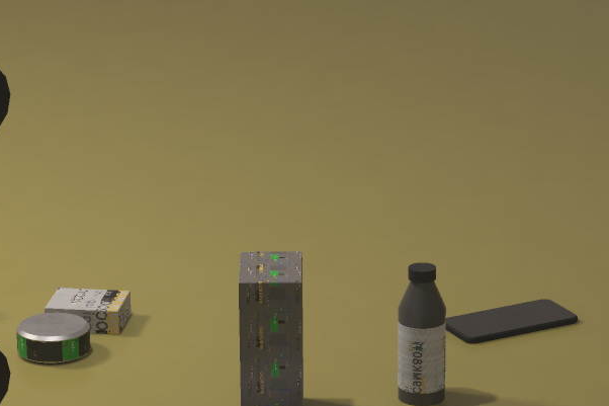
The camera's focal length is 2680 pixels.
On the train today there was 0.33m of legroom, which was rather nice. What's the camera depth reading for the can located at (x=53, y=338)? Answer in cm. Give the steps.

True span ≈ 8.3 cm
Edges: (17, 338), (89, 338)
Span in pixels = 89 − 17 = 72 px
Distance = focal length × true span / span in pixels = 2680 × 8.3 / 72 = 308.9 cm
